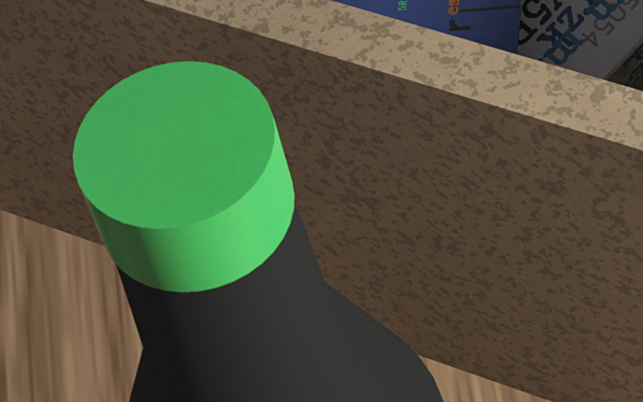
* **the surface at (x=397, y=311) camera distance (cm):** 57.2
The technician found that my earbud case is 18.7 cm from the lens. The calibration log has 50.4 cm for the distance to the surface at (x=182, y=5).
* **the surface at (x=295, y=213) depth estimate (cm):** 35.8
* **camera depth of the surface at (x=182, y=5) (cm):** 50.4
